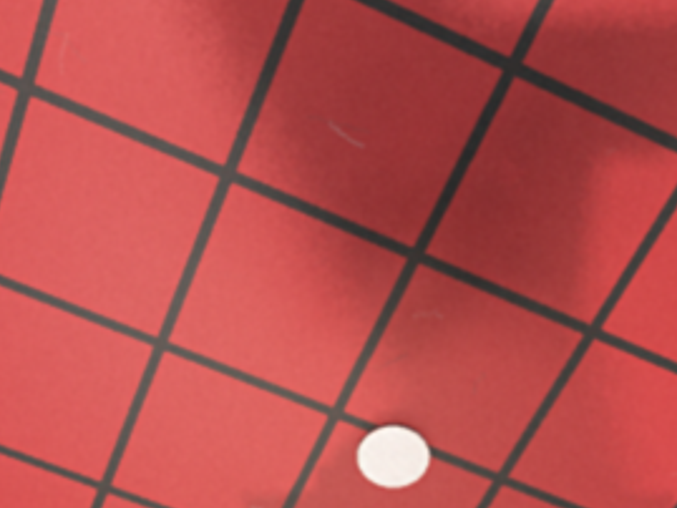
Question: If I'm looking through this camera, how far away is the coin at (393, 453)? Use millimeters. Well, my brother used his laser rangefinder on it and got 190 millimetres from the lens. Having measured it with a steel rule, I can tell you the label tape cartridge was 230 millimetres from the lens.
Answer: 190

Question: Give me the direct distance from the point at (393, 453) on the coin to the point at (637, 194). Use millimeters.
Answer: 76

